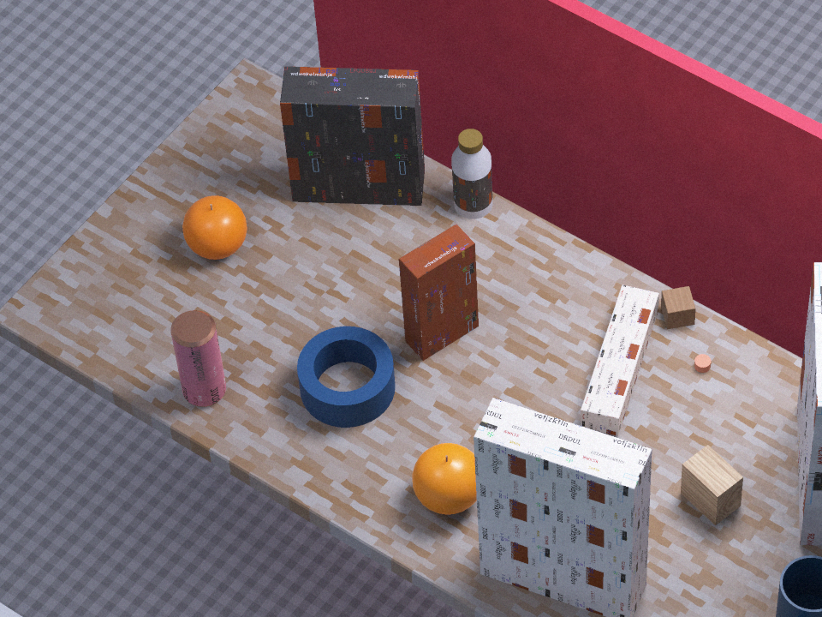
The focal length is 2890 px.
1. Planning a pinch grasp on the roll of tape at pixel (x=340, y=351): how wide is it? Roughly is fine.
0.1 meters.
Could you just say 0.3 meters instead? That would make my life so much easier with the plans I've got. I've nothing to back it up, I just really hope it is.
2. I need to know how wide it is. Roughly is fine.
0.1 meters.
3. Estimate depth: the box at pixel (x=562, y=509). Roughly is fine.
3.2 meters.
